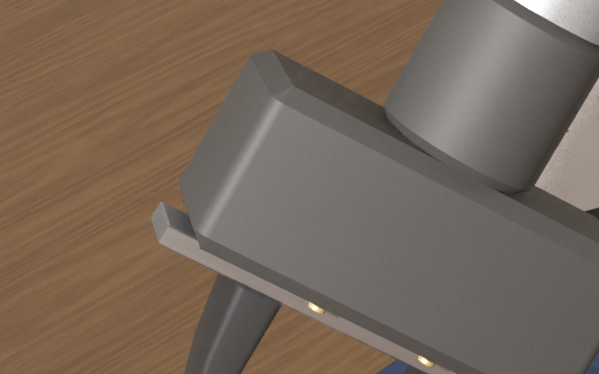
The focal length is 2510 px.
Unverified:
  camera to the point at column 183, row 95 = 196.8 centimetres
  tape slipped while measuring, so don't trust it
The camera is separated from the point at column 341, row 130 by 63.8 centimetres.
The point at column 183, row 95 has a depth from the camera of 330.2 centimetres.
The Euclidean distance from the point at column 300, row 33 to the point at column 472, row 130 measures 280.4 centimetres.
